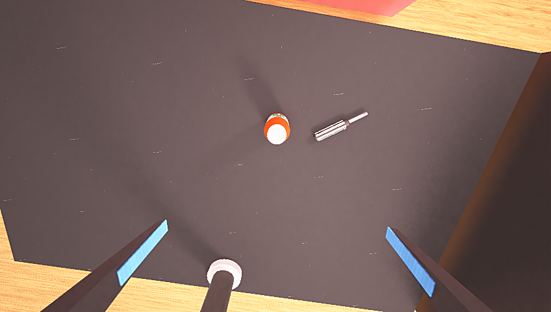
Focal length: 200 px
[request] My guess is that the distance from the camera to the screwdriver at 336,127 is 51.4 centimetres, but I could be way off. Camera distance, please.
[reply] about 42.2 centimetres
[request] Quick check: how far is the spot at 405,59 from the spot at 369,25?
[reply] about 9.7 centimetres
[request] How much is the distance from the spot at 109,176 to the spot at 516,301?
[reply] about 89.5 centimetres
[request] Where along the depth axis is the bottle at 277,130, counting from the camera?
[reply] about 31.7 centimetres
